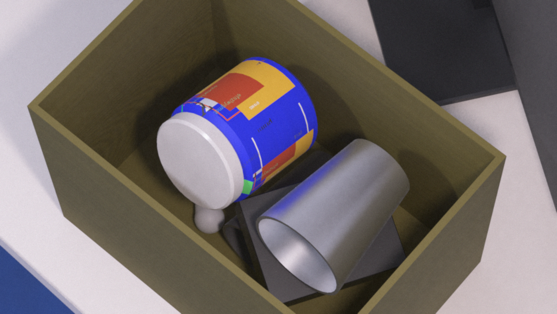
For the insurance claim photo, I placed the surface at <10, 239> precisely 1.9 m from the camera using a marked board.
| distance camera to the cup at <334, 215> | 1.65 m |
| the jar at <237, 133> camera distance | 1.68 m |
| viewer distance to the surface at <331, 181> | 1.67 m |
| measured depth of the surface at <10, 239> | 1.9 m |
